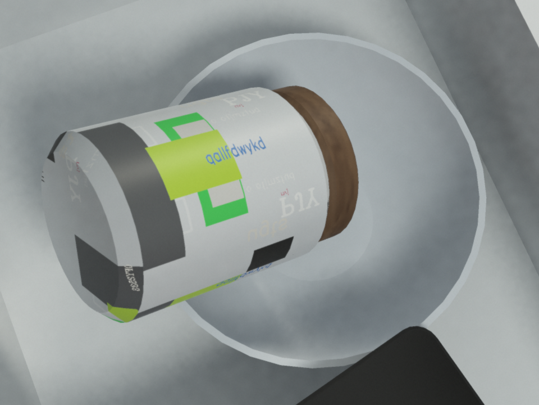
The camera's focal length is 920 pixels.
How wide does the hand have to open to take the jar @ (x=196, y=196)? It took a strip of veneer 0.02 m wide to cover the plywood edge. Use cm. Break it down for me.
Depth ≈ 34.2 cm
Edge pixels: (169, 107), (234, 280)
Size in the image = √((234 - 169)² + (280 - 107)²) = 185 px
Physical size = depth × size in the image / focal length = 34.2 × 185 / 920 = 6.9 cm
